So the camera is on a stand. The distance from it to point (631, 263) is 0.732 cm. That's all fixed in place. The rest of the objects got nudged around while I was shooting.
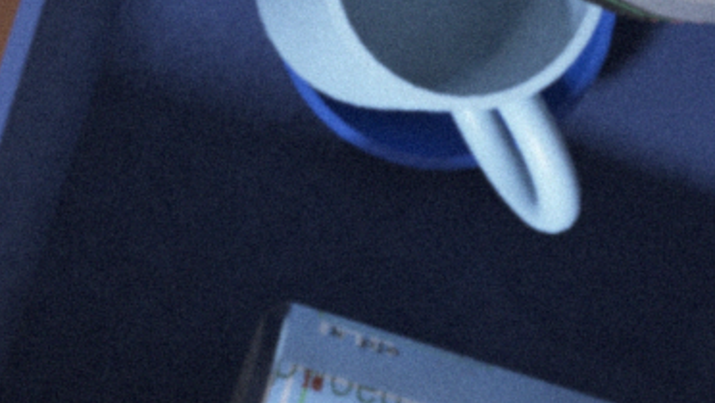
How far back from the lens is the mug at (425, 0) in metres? I'd say 0.709 m.
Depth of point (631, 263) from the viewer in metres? About 0.732 m, going by the photo. Is 0.732 cm a typo?
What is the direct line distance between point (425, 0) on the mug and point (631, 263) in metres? 0.088 m
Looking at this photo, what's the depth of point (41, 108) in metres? About 0.621 m from the camera.
